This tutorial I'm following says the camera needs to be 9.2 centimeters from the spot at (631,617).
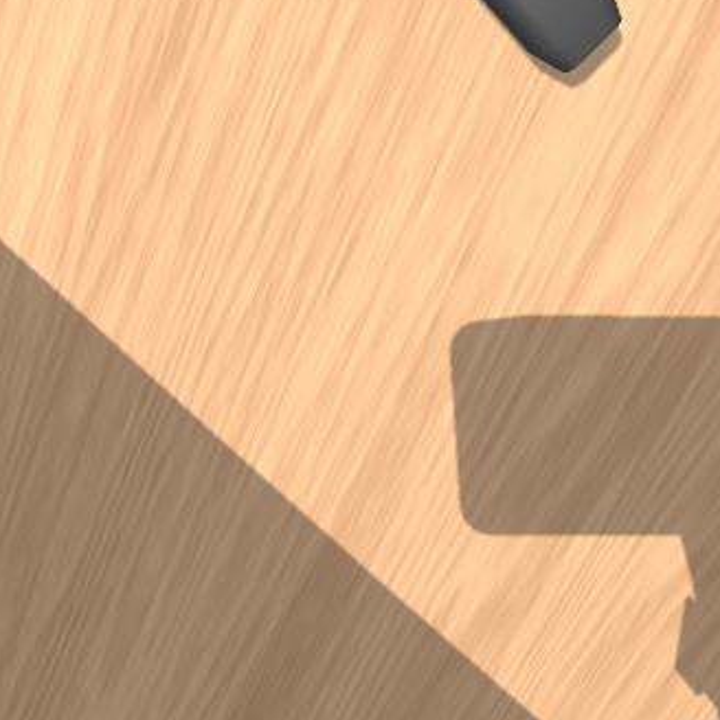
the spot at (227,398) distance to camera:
20.8 centimeters
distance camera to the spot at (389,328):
20.7 centimeters
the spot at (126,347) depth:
20.3 centimeters
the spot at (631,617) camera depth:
23.3 centimeters
